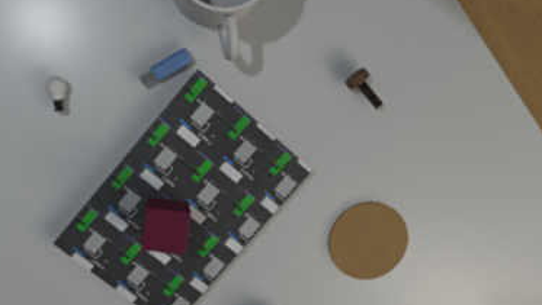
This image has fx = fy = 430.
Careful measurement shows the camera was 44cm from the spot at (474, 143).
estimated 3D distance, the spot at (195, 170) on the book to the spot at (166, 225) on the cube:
6cm.
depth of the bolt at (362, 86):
39cm.
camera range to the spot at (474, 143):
44cm.
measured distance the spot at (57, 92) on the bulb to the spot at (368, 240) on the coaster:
31cm.
